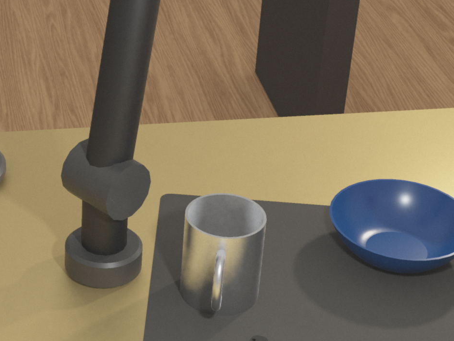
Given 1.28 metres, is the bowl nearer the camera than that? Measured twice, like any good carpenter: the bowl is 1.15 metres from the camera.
yes
